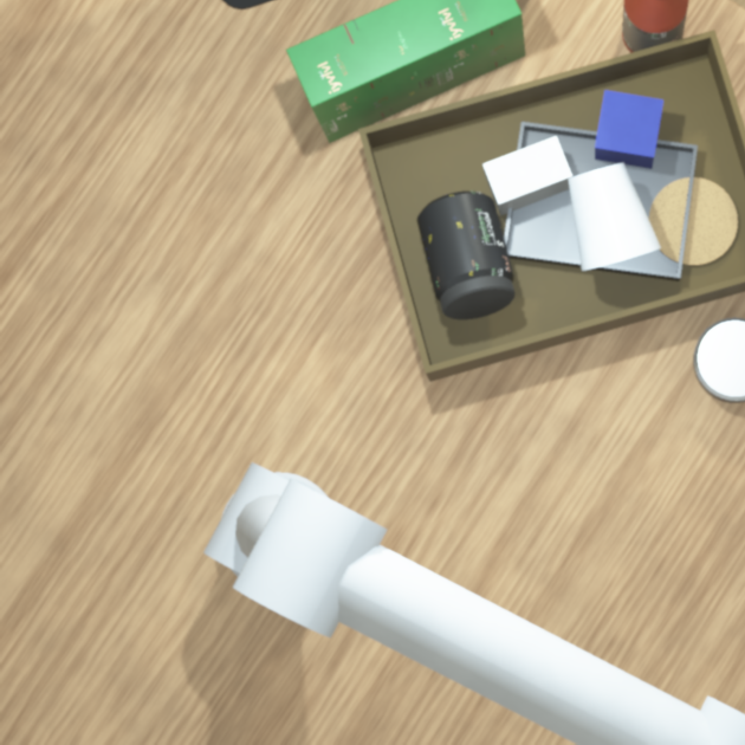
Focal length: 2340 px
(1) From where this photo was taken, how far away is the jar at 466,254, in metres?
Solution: approximately 2.34 m
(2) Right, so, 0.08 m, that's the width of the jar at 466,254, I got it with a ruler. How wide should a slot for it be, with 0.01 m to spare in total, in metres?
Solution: 0.09 m
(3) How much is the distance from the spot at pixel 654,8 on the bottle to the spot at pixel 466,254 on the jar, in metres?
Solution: approximately 0.31 m
